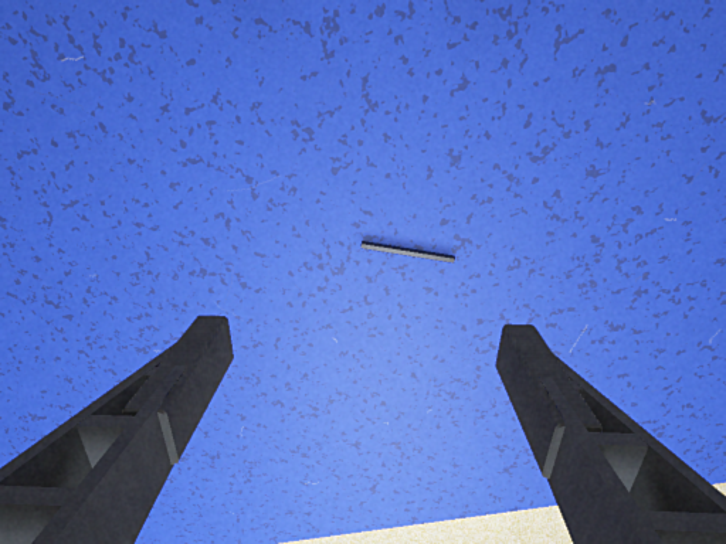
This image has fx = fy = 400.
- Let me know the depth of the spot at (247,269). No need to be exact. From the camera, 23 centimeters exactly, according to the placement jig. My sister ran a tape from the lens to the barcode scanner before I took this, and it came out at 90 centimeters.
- 23 centimeters
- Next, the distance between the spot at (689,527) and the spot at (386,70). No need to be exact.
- 18 centimeters
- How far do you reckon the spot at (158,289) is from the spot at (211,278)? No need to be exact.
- 4 centimeters
